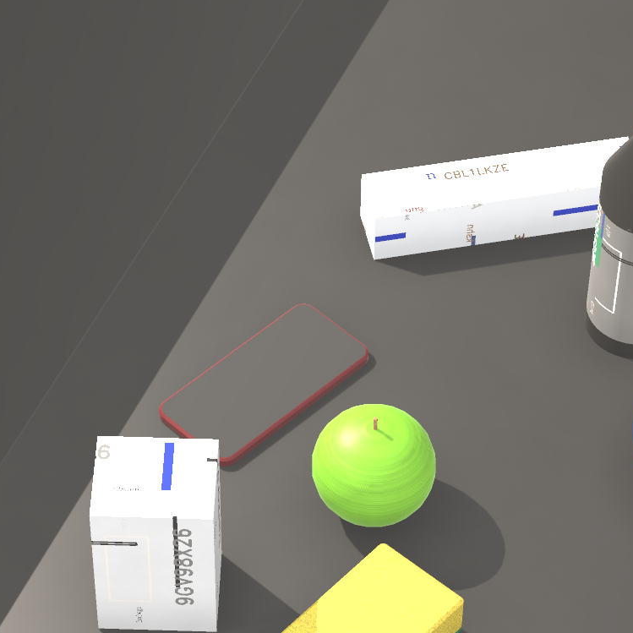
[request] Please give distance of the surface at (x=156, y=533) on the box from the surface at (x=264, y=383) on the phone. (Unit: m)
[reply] 0.23m
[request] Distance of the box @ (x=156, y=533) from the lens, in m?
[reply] 1.71m
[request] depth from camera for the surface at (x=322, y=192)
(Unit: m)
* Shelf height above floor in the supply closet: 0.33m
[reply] 2.05m
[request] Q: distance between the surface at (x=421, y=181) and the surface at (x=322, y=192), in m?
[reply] 0.09m
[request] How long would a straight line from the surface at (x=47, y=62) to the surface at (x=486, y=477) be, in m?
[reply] 0.45m
